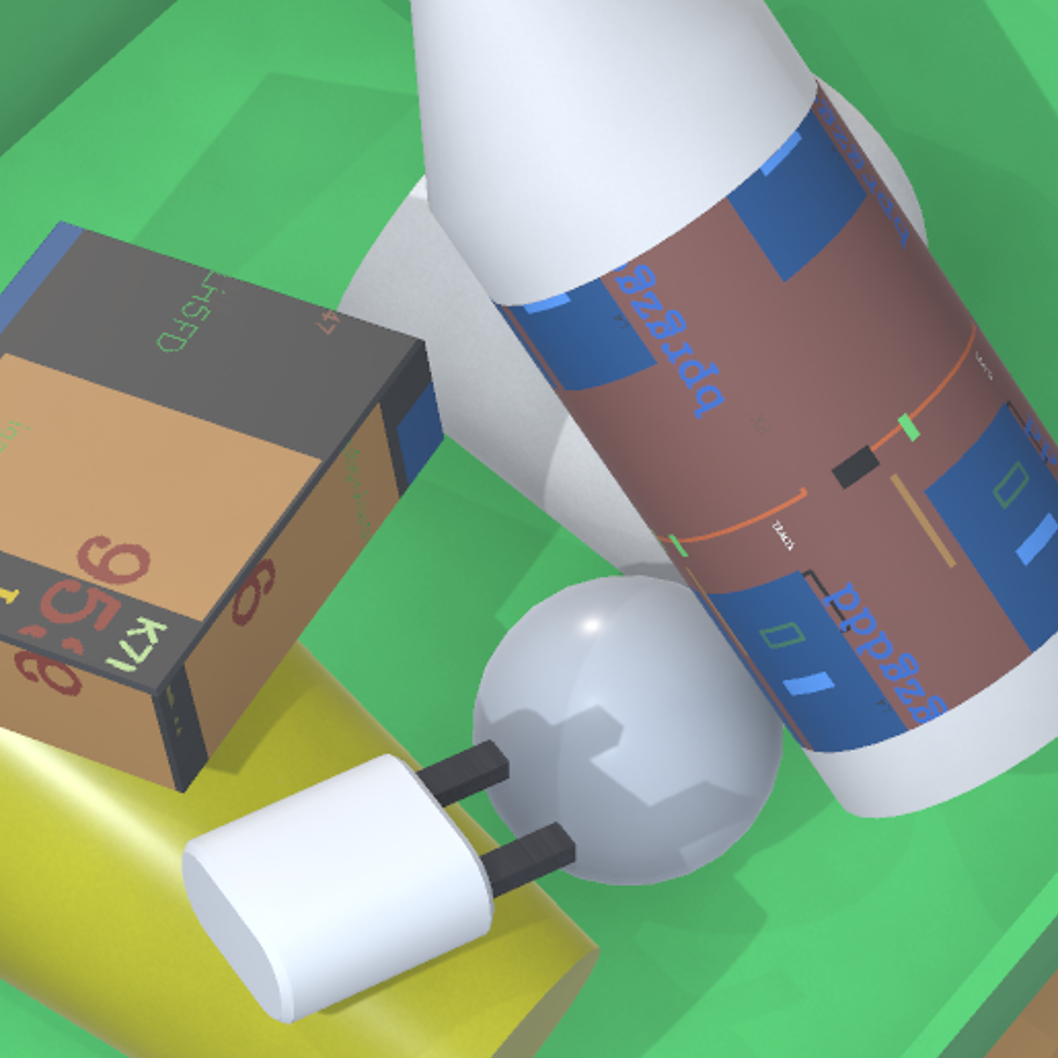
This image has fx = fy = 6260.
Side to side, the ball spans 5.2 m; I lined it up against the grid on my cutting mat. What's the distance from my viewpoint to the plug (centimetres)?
102.8 centimetres
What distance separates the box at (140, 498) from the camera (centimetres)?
103.4 centimetres
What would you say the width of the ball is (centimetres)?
I think there's been a mix-up: it looks like 5.2 centimetres, not 5.2 m.
